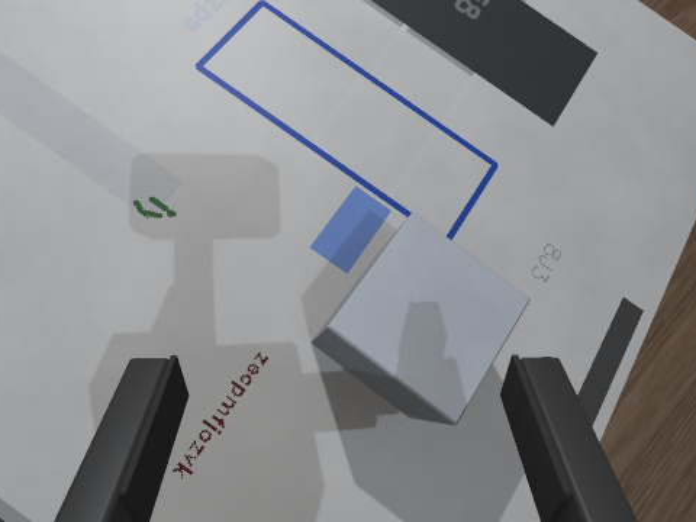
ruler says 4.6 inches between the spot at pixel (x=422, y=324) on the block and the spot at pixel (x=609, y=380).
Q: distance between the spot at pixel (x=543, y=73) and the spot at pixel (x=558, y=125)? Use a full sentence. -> The segment joining the spot at pixel (x=543, y=73) and the spot at pixel (x=558, y=125) has a length of 1.2 inches.
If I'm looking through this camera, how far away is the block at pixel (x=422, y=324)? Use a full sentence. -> The distance between the lens and the block at pixel (x=422, y=324) is 6.1 inches.
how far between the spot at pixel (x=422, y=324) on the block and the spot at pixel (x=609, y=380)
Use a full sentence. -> The distance from the spot at pixel (x=422, y=324) on the block to the spot at pixel (x=609, y=380) is 4.6 inches.
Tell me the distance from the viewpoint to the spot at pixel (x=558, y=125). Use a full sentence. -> The spot at pixel (x=558, y=125) has a depth from the camera of 9.8 inches.
